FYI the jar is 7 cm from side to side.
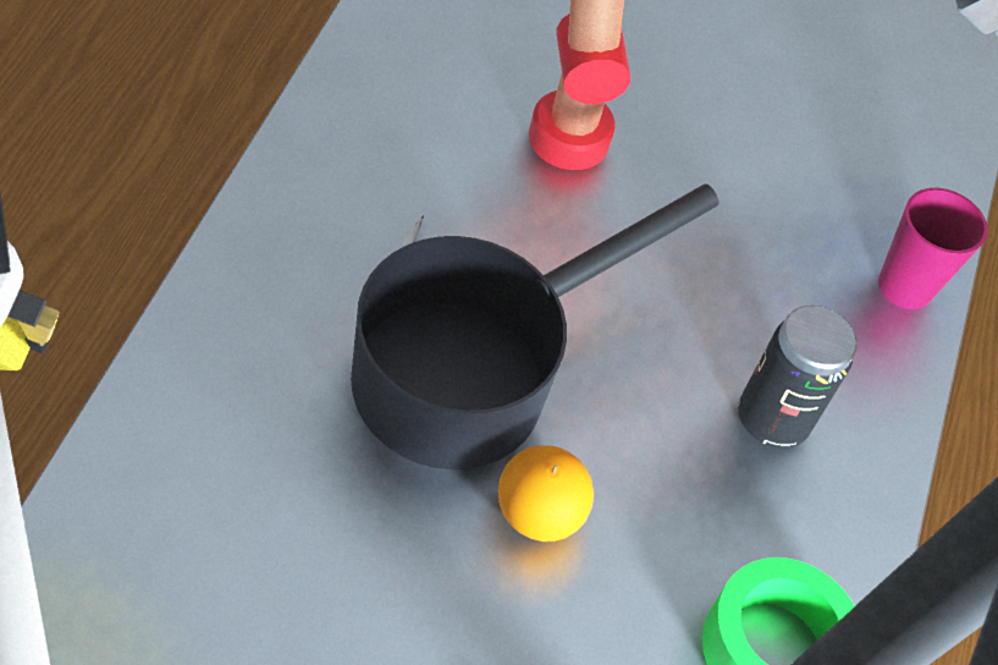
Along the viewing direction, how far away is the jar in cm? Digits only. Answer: 142
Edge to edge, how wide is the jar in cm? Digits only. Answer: 7
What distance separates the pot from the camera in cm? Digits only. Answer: 157
